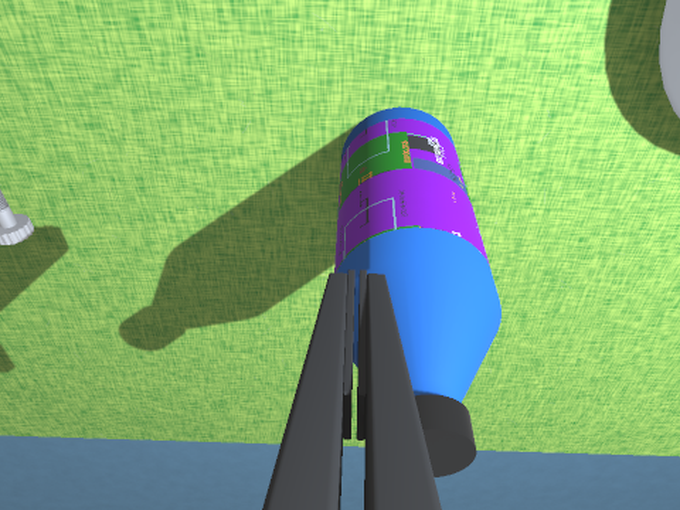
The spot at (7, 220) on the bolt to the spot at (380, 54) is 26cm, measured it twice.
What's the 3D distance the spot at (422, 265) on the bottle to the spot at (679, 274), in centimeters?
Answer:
28.1
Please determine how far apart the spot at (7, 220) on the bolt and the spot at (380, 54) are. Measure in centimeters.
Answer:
26
